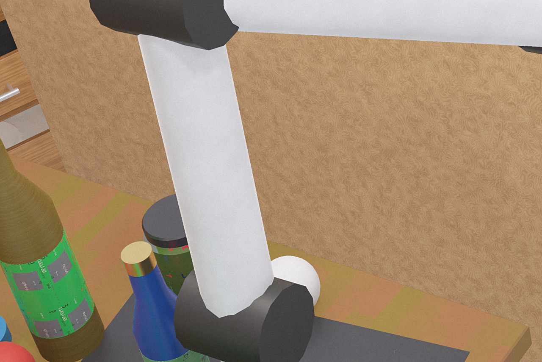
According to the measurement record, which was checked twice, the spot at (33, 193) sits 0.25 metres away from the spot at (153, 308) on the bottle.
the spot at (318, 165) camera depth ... 2.76 metres
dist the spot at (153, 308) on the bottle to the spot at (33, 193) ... 0.25 metres
